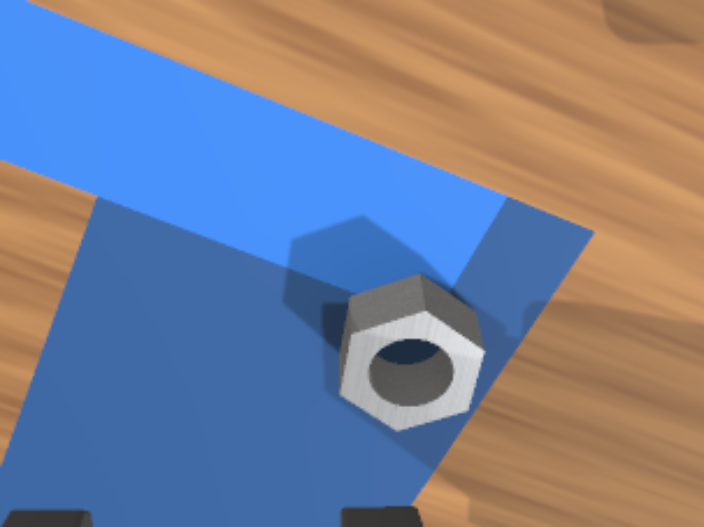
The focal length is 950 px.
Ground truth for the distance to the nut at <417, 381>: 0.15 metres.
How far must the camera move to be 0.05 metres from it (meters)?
It works out to 0.1 metres.
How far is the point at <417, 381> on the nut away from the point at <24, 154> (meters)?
I get 0.068 metres.
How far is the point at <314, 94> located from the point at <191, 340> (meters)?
Straight line: 0.046 metres.
